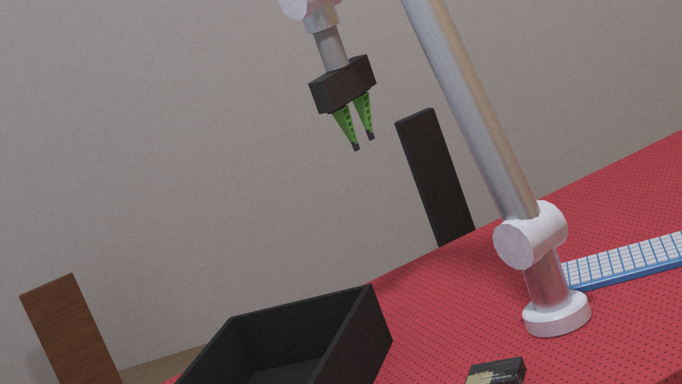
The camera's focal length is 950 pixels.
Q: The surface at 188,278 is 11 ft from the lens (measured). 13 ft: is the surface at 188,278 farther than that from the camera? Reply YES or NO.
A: NO
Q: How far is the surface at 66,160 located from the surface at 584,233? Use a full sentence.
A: As the crow flies, the surface at 66,160 to the surface at 584,233 is 7 ft.
